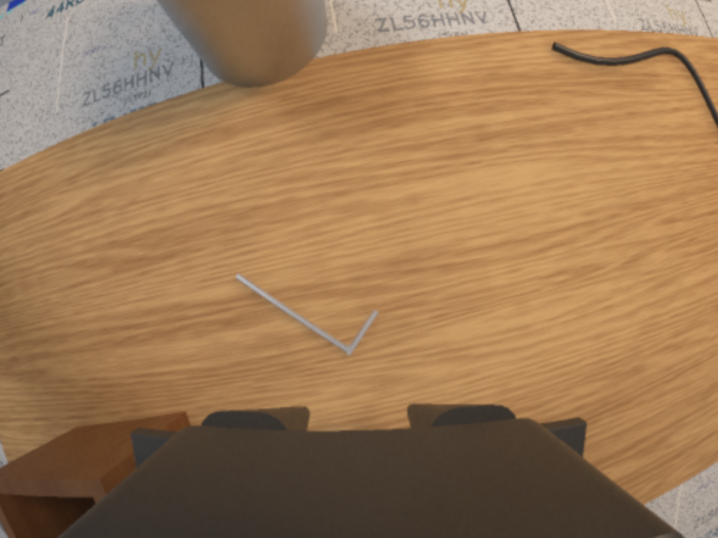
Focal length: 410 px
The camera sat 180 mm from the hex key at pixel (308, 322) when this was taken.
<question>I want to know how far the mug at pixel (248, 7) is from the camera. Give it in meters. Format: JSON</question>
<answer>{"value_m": 0.121}</answer>
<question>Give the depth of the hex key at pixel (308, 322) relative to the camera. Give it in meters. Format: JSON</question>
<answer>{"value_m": 0.18}</answer>
